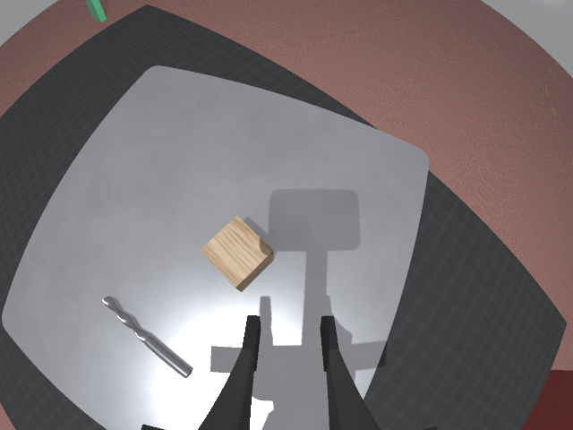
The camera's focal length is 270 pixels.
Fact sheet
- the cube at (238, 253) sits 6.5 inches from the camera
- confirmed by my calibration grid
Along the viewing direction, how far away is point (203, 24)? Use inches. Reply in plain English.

Measured from the camera, point (203, 24) is 54.7 inches away.

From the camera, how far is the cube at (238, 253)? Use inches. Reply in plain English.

The depth of the cube at (238, 253) is 6.5 inches.

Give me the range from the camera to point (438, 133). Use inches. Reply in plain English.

Measured from the camera, point (438, 133) is 44.9 inches away.

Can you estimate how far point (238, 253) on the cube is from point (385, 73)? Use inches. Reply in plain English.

The straight-line distance between point (238, 253) on the cube and point (385, 73) is 57.8 inches.

